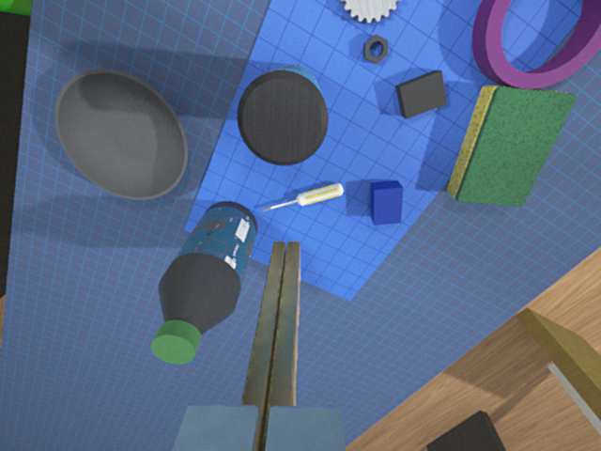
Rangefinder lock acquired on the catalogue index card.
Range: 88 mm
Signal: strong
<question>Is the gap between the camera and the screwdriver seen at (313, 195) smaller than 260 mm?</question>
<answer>No</answer>
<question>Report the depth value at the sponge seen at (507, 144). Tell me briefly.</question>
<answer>The camera is 276 mm from the sponge seen at (507, 144).</answer>
